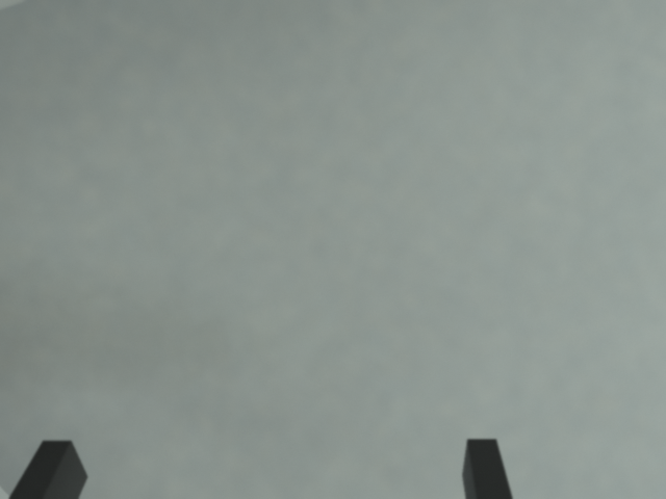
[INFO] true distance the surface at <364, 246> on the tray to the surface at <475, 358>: 0.04 metres
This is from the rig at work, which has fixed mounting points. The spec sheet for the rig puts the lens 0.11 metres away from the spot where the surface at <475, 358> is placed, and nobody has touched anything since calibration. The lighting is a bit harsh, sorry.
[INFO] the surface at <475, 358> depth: 0.11 metres
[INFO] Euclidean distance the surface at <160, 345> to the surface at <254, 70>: 0.05 metres
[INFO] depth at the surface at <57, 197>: 0.09 metres
